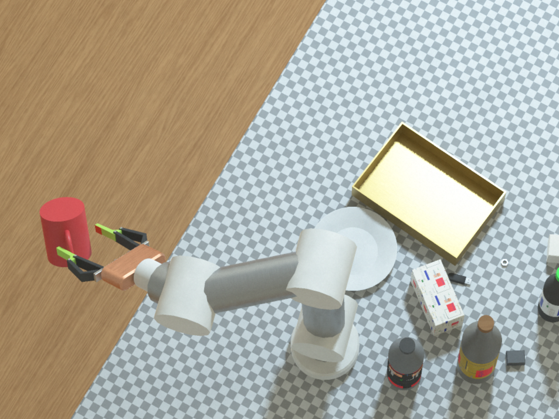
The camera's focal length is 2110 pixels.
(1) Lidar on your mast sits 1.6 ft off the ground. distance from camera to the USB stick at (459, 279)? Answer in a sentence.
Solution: The depth at the USB stick at (459, 279) is 13.9 ft.
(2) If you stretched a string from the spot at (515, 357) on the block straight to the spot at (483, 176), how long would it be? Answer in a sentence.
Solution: The direct distance between the spot at (515, 357) on the block and the spot at (483, 176) works out to 1.2 ft.
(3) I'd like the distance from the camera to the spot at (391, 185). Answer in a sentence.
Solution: The camera is separated from the spot at (391, 185) by 14.1 ft.
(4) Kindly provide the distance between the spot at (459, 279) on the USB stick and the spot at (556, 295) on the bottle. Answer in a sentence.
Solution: The 3D distance between the spot at (459, 279) on the USB stick and the spot at (556, 295) on the bottle comes to 0.8 ft.
